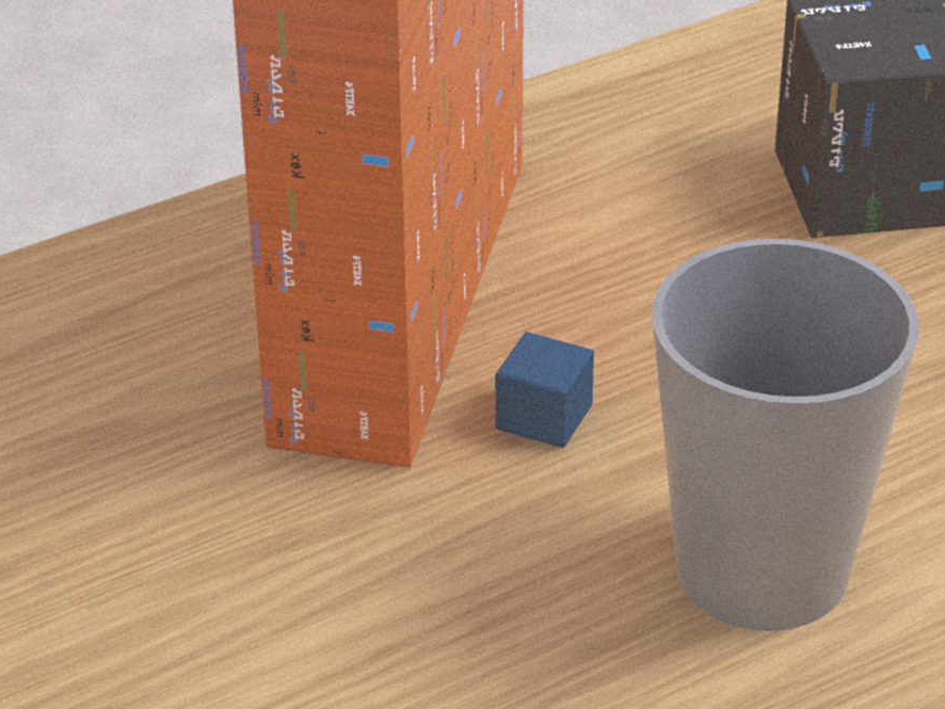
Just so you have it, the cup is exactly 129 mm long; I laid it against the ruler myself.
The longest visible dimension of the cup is 129 mm.
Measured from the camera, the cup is 817 mm away.
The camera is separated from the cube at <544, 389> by 933 mm.
